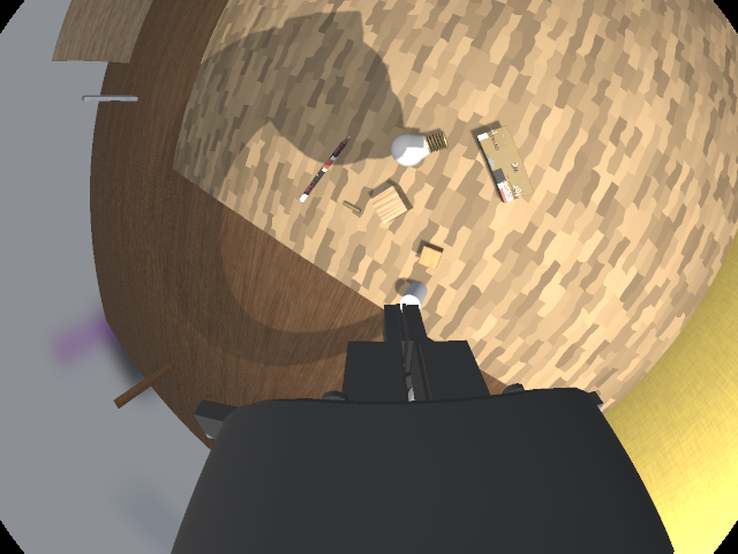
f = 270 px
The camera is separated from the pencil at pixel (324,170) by 16.3 inches.
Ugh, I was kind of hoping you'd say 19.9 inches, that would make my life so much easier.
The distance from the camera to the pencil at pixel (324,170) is 16.3 inches.
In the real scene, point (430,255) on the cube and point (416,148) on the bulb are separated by 5.8 inches, point to point.
